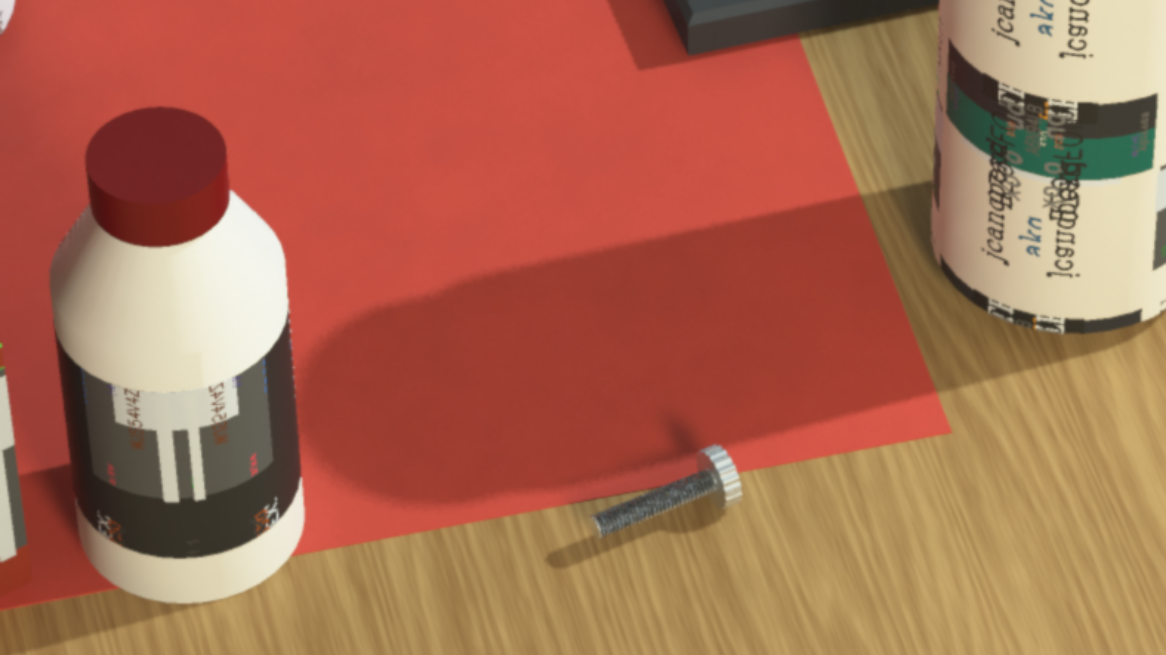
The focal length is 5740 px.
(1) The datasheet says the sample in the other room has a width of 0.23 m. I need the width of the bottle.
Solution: About 0.05 m across.
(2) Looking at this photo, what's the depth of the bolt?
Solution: Somewhere near 1.3 m.
